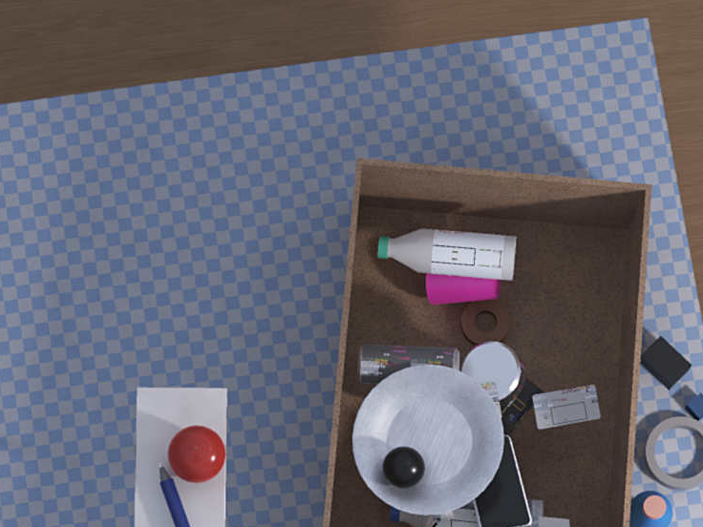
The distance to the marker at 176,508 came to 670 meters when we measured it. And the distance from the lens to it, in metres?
It looks closer to 4 meters, so I'd double-check that 670 meters.
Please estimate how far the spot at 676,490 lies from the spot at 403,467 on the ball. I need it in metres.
about 0.4 meters
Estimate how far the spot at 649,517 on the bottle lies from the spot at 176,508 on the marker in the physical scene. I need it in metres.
about 0.6 meters
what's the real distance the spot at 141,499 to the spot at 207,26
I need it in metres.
about 1.3 meters
